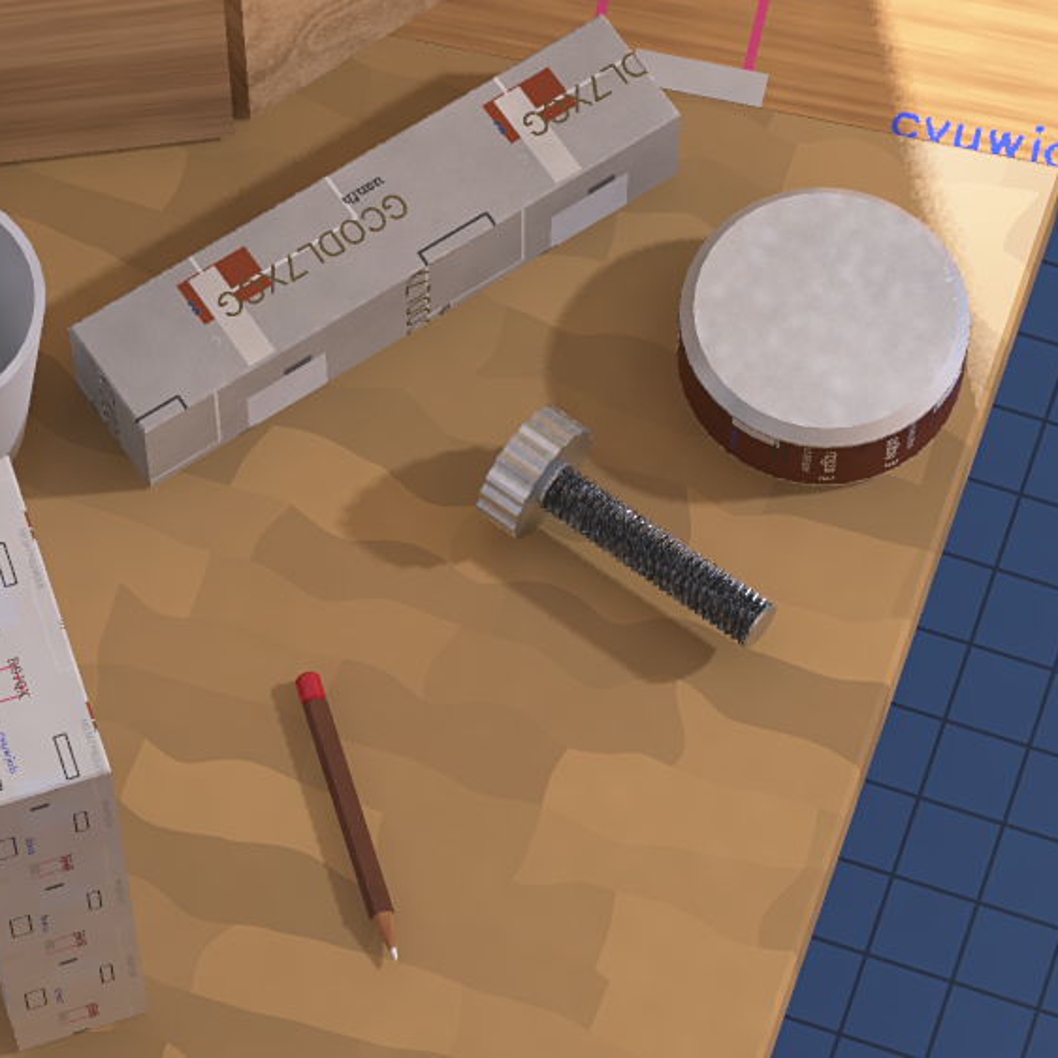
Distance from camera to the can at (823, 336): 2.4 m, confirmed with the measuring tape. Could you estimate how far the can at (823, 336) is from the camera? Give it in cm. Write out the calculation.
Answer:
Depth = 240.0 cm, as given
Answer: 240.0 cm
